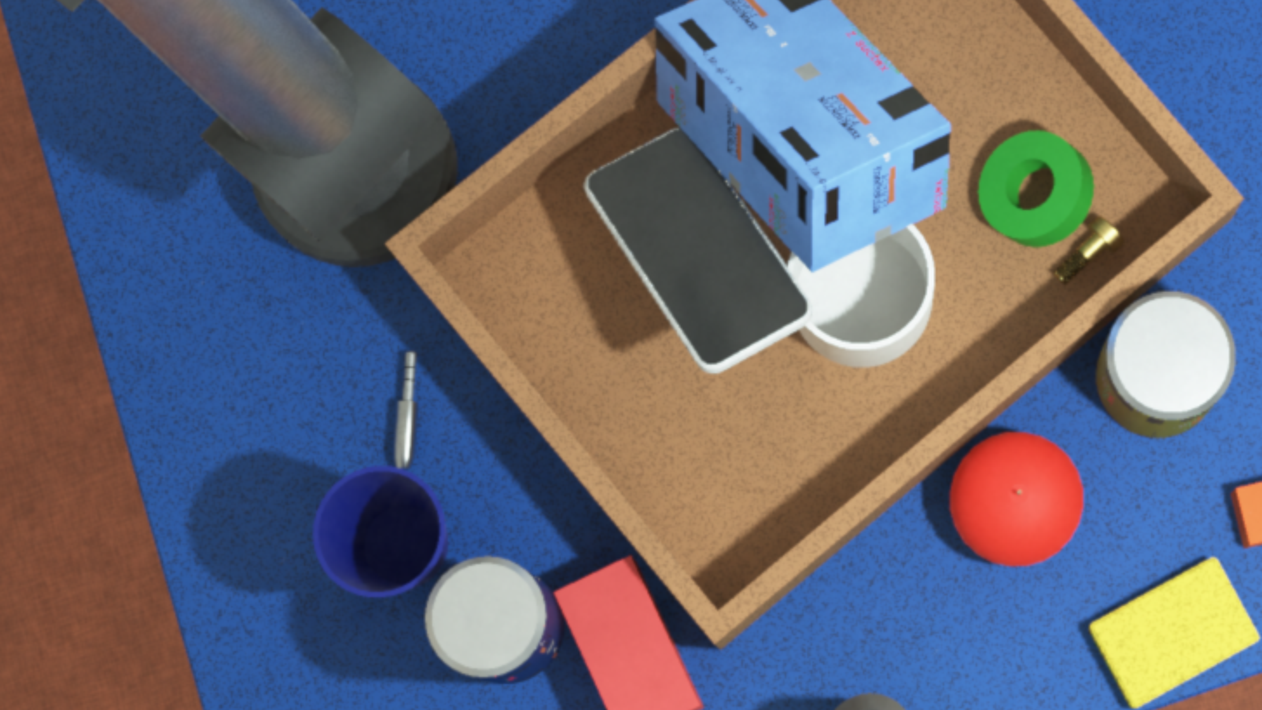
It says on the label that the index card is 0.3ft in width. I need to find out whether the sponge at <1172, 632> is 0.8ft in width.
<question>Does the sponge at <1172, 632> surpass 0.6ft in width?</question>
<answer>No.</answer>
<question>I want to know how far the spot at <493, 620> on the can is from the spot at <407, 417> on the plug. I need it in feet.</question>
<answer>0.6ft.</answer>
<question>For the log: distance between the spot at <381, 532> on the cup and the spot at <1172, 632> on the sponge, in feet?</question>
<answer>1.5ft.</answer>
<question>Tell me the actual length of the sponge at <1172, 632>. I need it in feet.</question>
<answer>0.3ft.</answer>
